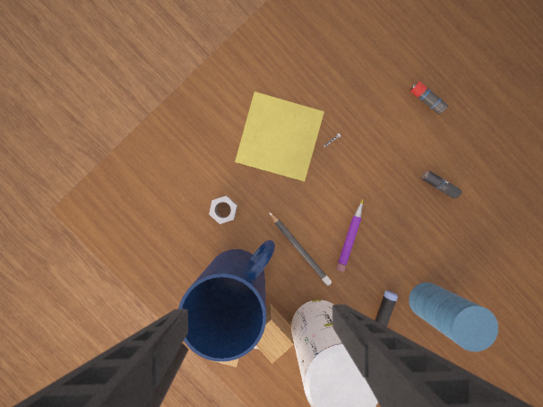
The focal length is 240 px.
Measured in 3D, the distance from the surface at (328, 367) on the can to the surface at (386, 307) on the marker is 0.141 m.
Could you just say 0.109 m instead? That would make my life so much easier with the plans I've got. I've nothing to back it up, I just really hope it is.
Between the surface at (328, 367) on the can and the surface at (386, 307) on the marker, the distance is 0.141 m.
